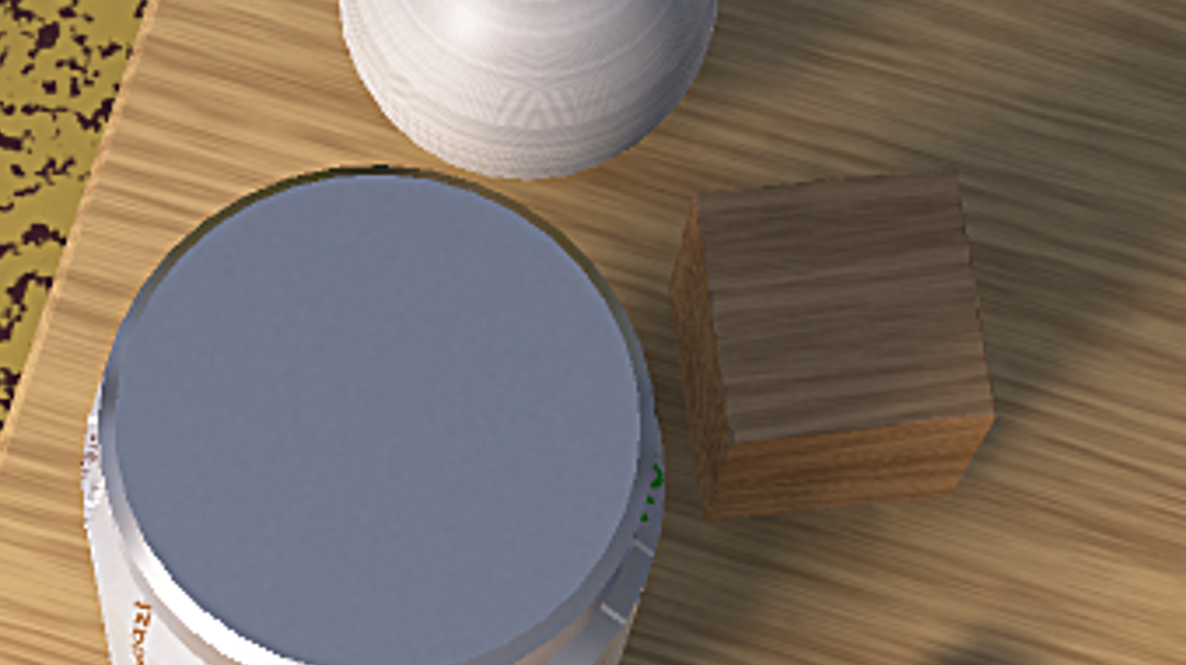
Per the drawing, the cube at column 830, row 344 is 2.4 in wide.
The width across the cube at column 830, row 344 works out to 2.4 in.
